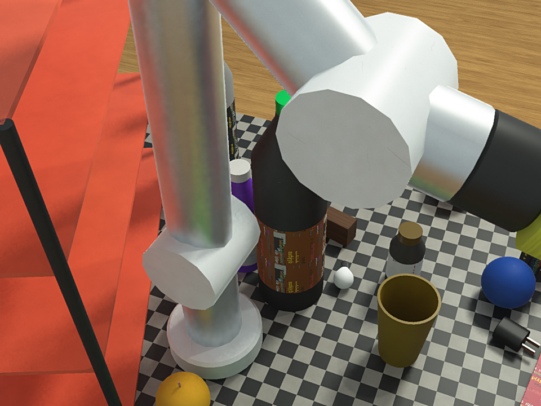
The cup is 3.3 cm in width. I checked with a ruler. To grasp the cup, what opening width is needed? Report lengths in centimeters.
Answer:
3.3
